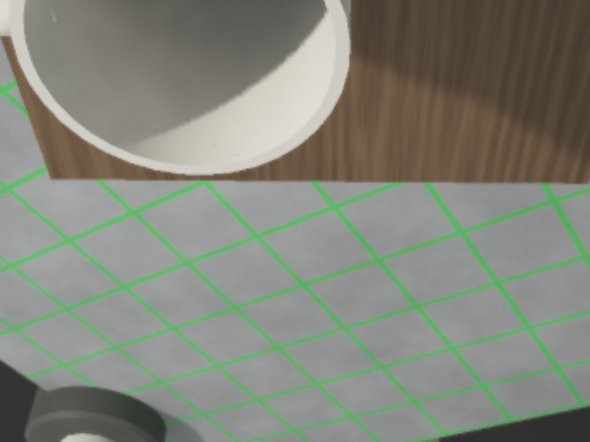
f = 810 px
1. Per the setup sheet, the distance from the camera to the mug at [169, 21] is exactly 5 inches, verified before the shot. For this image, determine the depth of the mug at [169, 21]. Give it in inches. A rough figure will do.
5 inches
